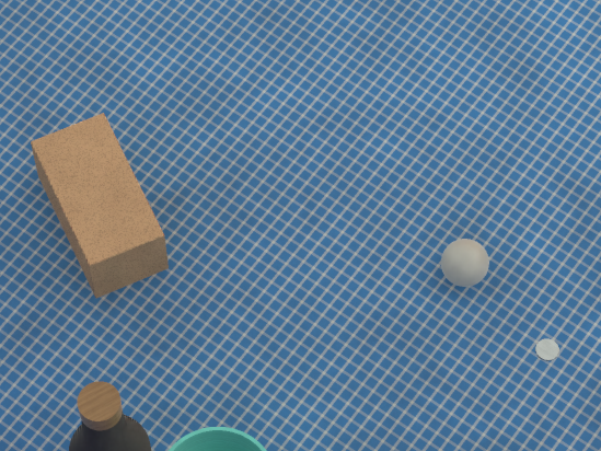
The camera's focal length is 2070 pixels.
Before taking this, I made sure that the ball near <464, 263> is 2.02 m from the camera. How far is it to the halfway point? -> 1.01 m.
